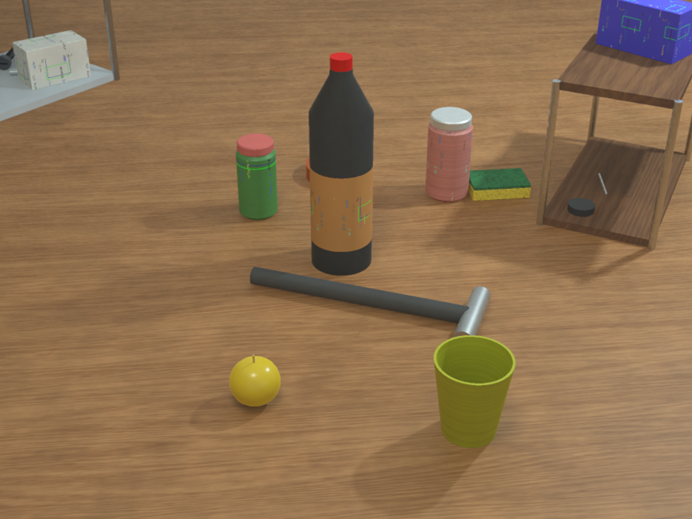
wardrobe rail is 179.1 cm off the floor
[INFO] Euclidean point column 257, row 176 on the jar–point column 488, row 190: 37.7 cm
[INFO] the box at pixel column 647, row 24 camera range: 147 cm
